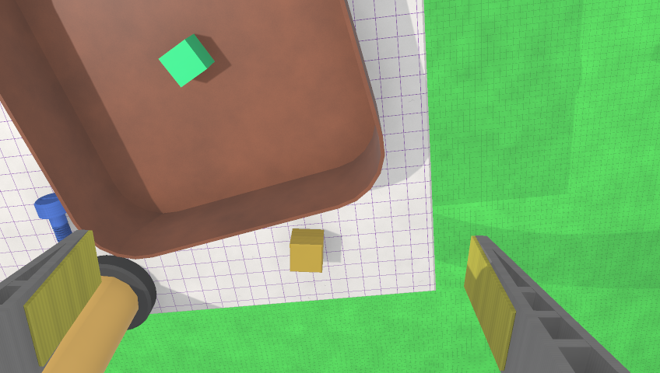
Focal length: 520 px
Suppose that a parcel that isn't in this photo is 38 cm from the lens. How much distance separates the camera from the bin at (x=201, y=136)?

49.6 cm

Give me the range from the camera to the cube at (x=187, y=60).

43.6 cm

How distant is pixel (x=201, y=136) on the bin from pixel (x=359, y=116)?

15.1 cm

